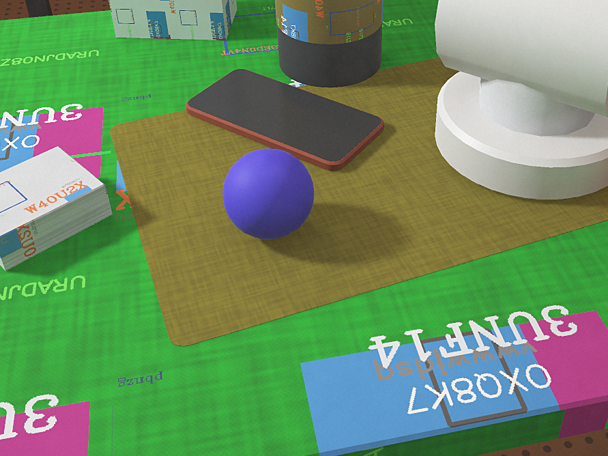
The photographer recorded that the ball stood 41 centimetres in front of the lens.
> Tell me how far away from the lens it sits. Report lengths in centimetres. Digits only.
41
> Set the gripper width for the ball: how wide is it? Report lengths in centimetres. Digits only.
4.7
